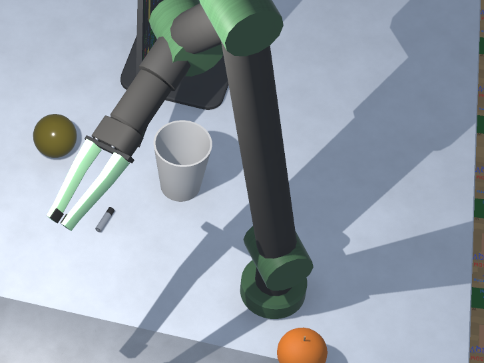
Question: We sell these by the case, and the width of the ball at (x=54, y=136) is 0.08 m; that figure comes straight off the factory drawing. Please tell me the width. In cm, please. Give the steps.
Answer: Actual span ~ 8.0 cm, as given
There's nothing to calculate: the width is 8.0 cm.
